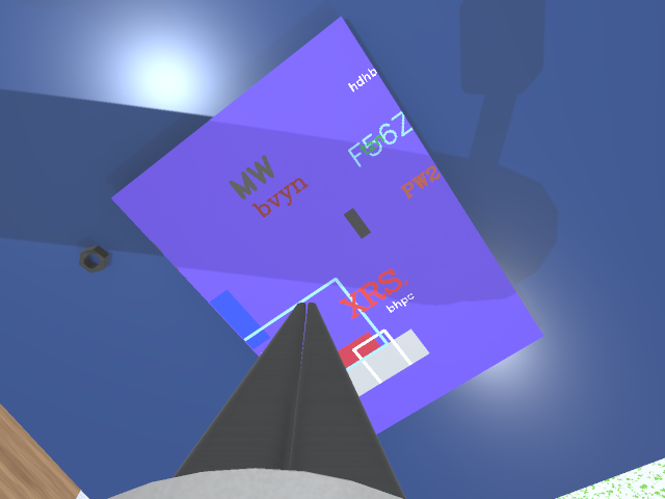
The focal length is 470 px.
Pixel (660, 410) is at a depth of 32.1 cm.
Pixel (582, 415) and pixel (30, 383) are 36.1 cm apart.
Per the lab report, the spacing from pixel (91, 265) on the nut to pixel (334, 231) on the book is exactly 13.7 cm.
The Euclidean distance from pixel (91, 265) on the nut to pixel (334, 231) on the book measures 13.7 cm.
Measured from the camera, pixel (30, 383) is 29.1 cm away.
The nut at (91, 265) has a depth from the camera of 26.1 cm.
